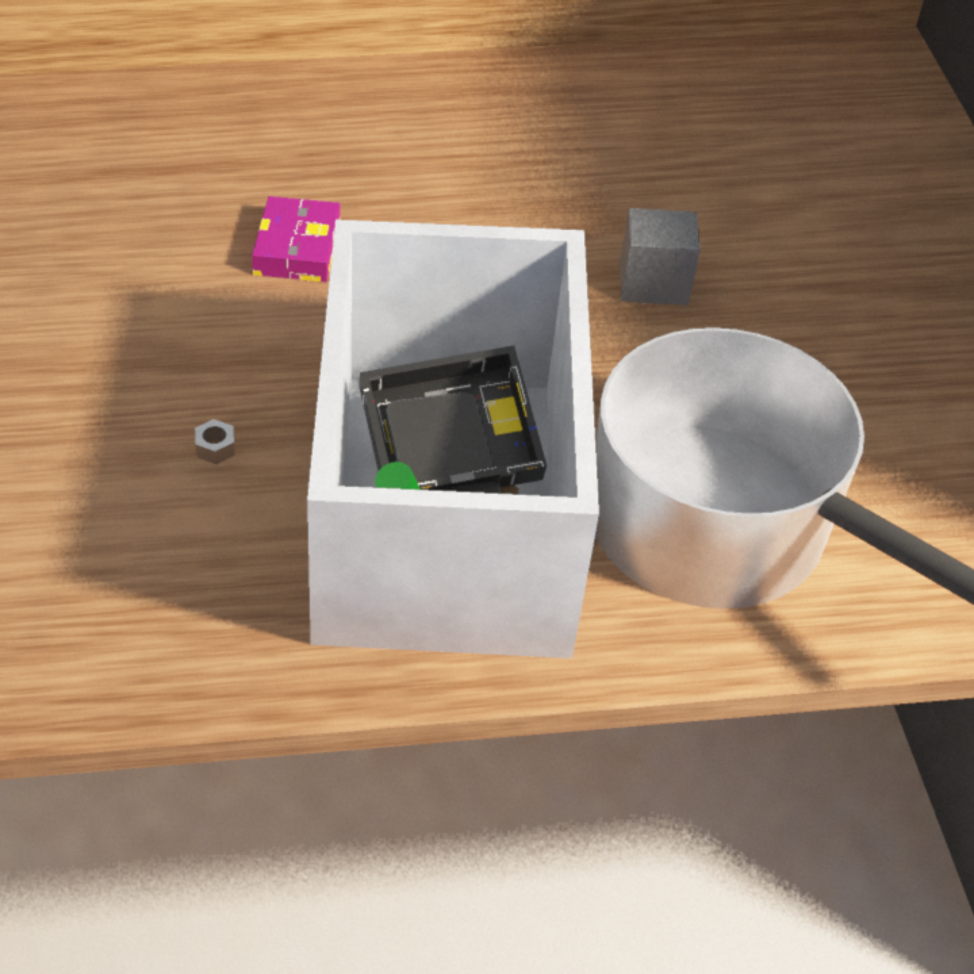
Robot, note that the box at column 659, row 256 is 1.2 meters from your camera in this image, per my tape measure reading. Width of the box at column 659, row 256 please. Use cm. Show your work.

Depth ≈ 120.0 cm (your figure)
Opposite edges: (621, 254), (697, 258)
Size in the image = sqrt((697 - 621)^2 + (258 - 254)^2) = 76 px
Focal length ≈ 1650 px
Real size = depth * size in the image / focal length = 120.0 * 76 / 1650 = 5.5 cm
